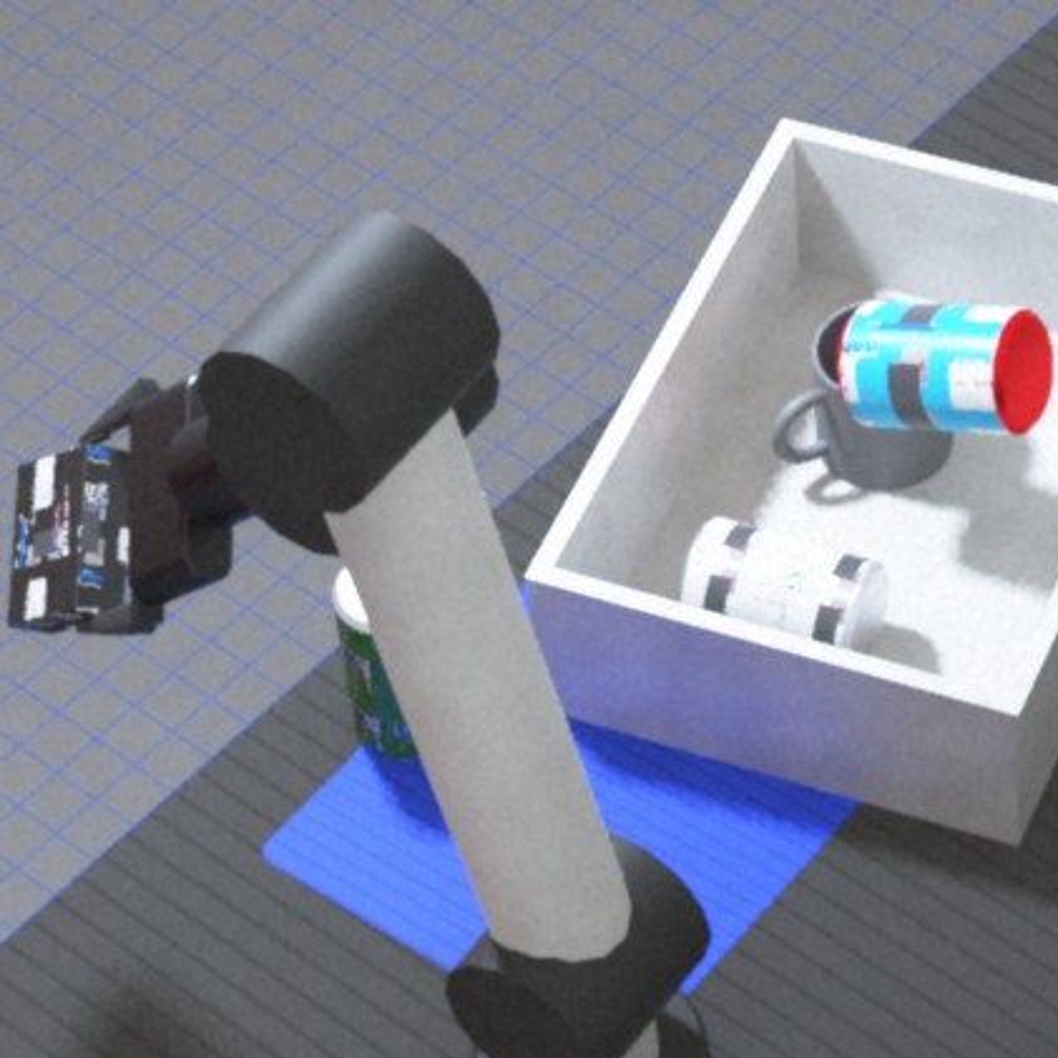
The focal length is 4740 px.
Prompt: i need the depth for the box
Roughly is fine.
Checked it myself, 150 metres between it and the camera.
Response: That 150 metres doesn't fit this picture. I'd estimate 2.5 metres.

